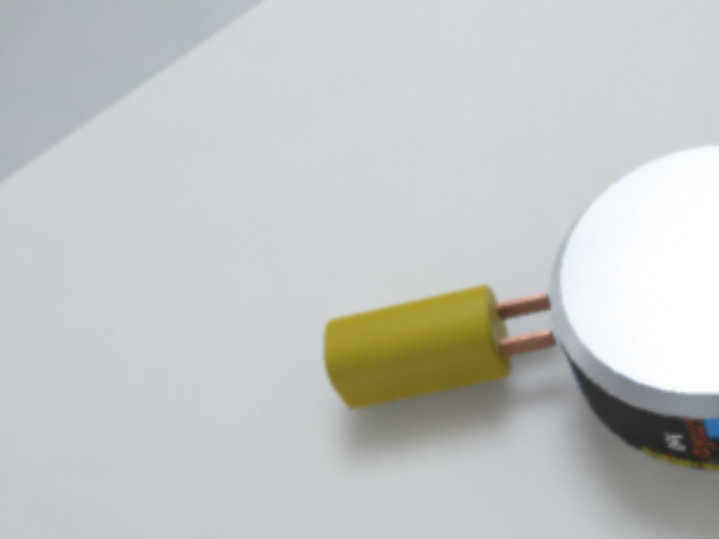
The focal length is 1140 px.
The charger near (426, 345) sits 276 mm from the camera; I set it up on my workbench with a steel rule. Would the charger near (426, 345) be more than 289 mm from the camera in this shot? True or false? False
